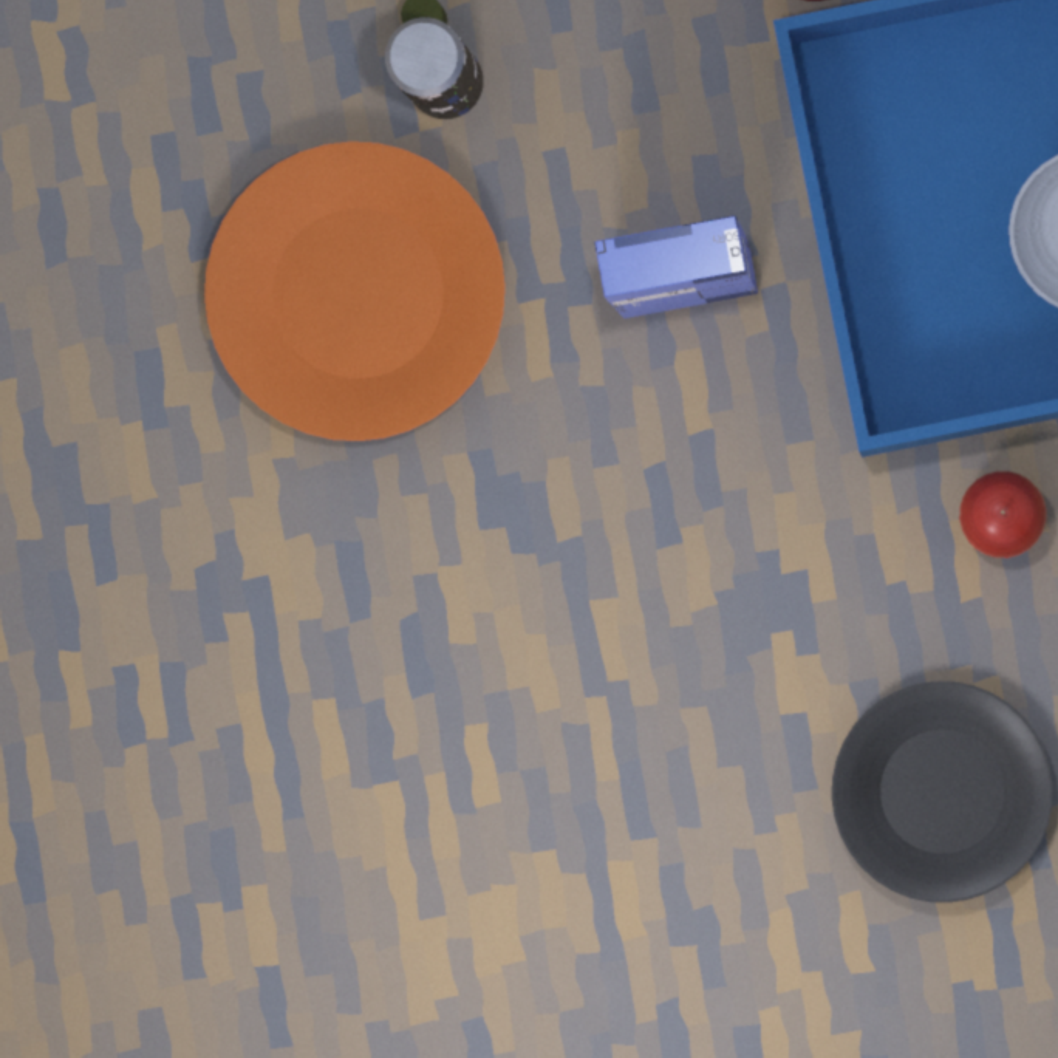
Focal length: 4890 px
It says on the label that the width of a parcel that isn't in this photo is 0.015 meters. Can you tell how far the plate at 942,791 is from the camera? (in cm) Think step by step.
Real size ≈ 15.1 cm
Opposite edges: (832, 781), (1050, 801)
Apparent size = √((1050 - 832)² + (801 - 781)²) = 219 px
Distance from the camera = focal length × real size / apparent size = 4890 × 15.1 / 219 = 337.2 cm
